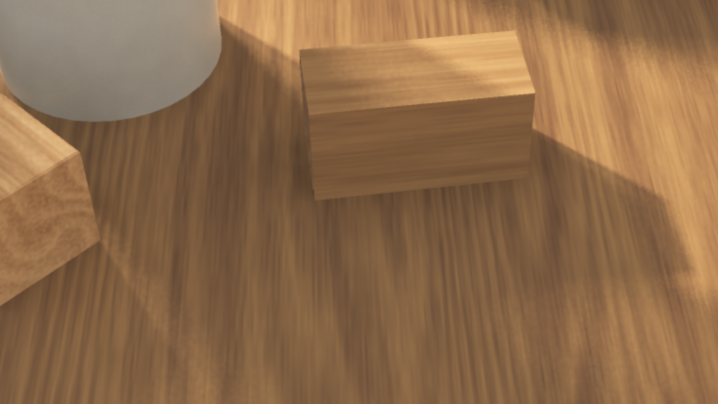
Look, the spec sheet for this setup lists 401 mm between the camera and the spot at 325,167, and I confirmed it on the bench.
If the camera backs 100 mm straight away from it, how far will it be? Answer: Going by the figure you gave, it's 501 mm.
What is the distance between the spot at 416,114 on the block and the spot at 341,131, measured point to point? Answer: 22 mm
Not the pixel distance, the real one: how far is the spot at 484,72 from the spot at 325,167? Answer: 54 mm
